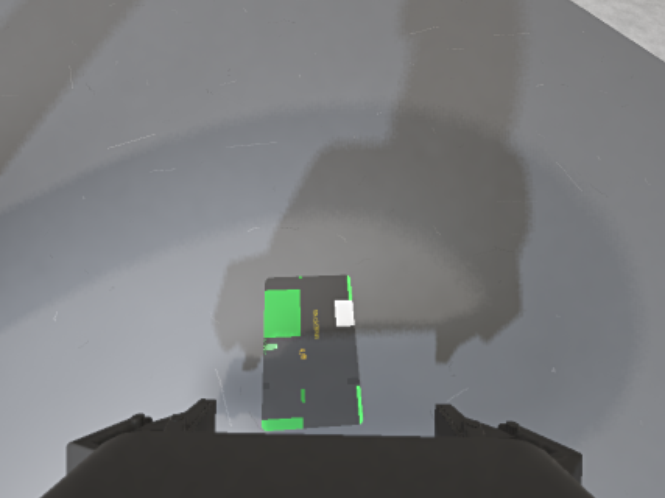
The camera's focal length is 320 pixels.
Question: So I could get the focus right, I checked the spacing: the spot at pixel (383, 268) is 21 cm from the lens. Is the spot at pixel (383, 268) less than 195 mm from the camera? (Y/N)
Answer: N

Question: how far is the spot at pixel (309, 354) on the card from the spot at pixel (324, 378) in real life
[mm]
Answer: A straight line from the spot at pixel (309, 354) on the card to the spot at pixel (324, 378) would be 16 mm long.

